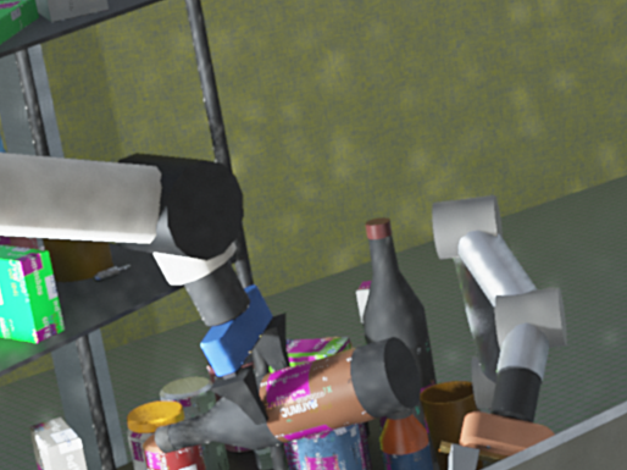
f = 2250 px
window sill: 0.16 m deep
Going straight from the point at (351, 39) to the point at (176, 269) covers 3.72 m.
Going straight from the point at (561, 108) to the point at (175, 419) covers 3.83 m.
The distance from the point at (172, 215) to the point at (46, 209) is 0.15 m.
